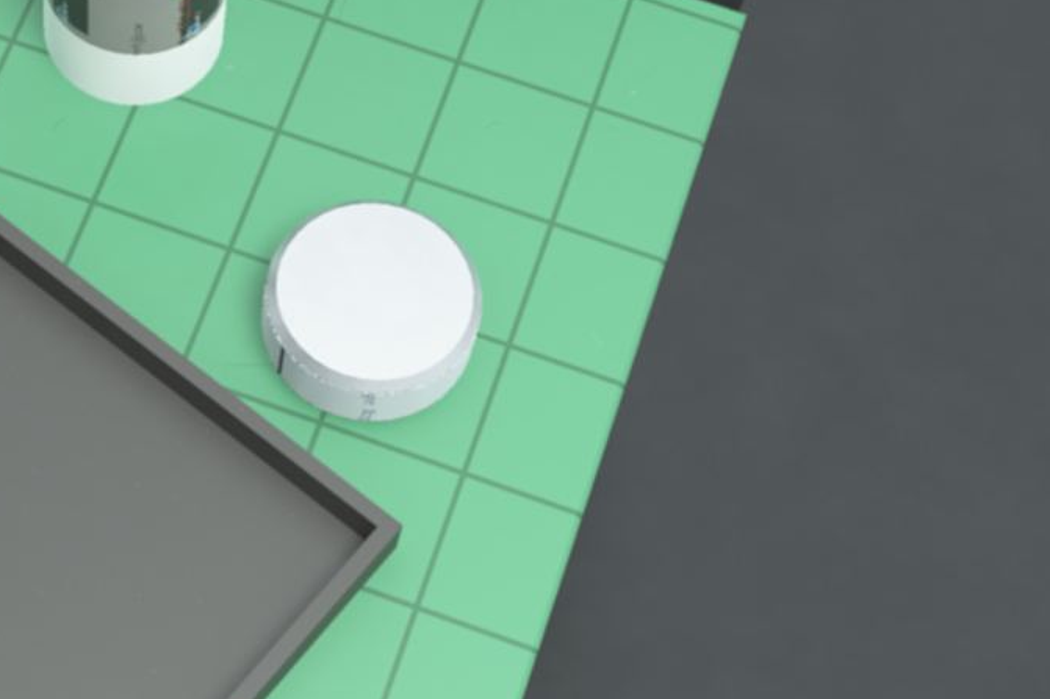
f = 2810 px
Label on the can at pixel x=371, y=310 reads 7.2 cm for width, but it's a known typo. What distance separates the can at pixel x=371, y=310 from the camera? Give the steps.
Actual span ≈ 8.3 cm
Endpoints: (267, 284), (475, 336)
Apparent span = sqrt((475 - 267)^2 + (336 - 284)^2) = 214 px
Depth = focal length * actual span / apparent span = 2810 * 8.3 / 214 = 109.0 cm
